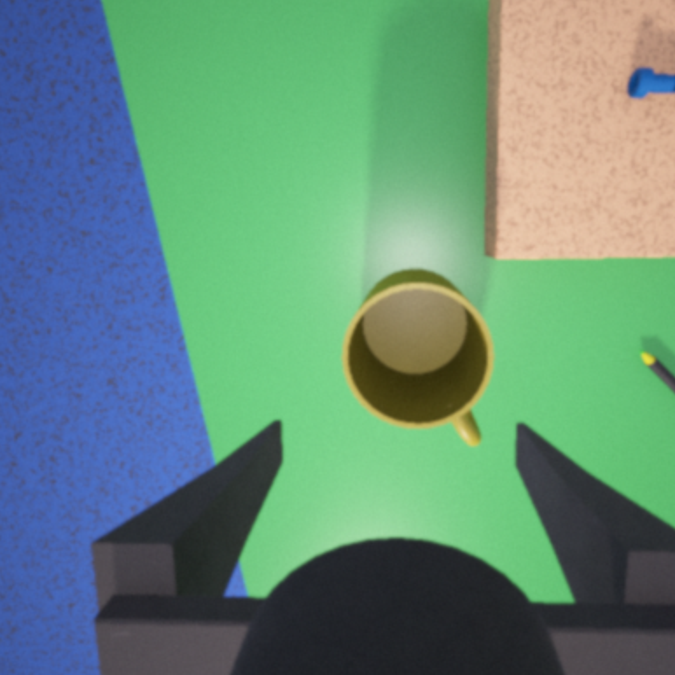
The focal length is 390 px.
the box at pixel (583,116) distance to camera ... 193mm
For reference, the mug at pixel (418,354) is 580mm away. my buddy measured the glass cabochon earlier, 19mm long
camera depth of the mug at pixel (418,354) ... 580mm
